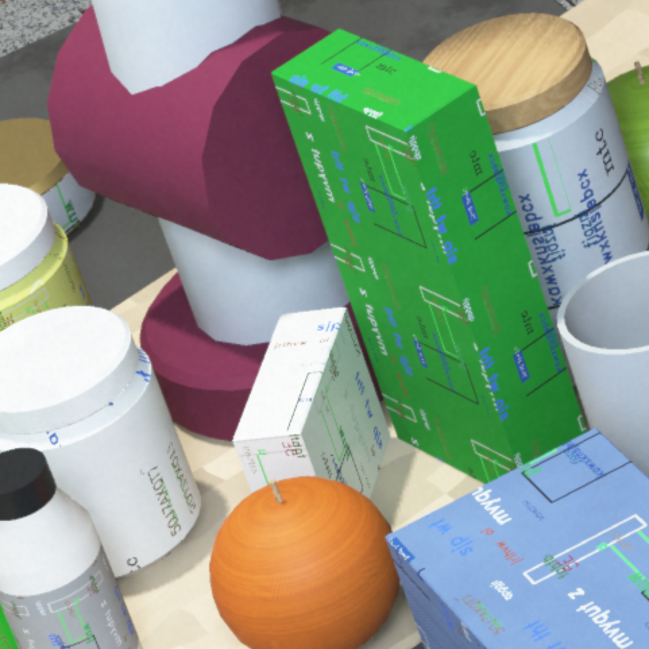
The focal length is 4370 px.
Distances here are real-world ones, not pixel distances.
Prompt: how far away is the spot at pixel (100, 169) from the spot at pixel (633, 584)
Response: ~0.35m

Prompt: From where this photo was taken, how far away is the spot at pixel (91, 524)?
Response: ~1.72m

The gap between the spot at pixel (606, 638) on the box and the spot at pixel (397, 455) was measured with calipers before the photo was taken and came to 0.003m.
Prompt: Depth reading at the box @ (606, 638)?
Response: ~1.59m

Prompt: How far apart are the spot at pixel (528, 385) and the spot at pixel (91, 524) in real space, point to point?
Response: ~0.18m

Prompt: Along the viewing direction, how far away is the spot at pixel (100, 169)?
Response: ~1.85m

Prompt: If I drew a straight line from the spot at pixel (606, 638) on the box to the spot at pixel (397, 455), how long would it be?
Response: About 0.26m, going by the photo. Is 0.003m a typo?

